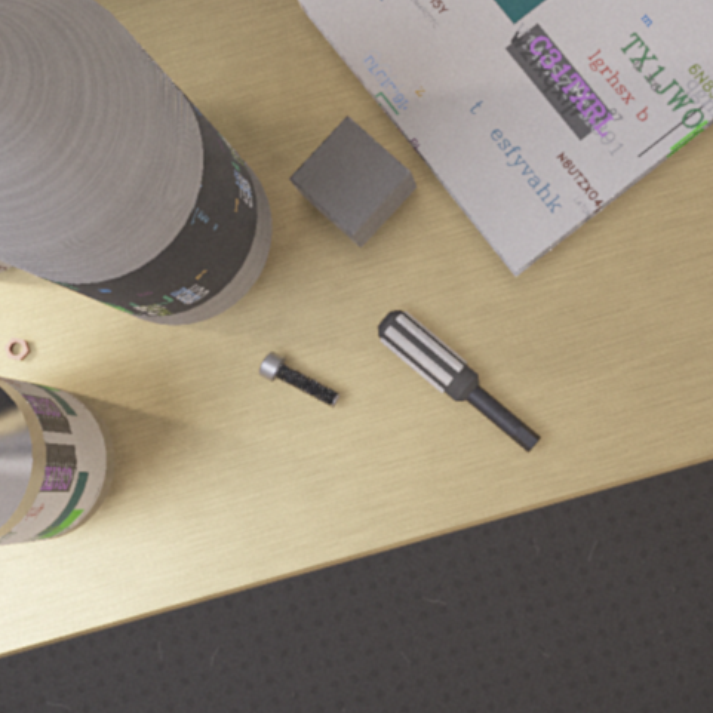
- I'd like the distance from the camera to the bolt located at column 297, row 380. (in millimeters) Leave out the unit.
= 715
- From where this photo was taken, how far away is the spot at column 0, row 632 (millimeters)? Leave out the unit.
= 731
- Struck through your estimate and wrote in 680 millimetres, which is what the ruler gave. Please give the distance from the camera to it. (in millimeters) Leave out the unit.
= 680
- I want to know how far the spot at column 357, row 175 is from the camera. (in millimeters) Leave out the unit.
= 643
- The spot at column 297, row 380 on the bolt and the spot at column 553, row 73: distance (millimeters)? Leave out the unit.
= 165
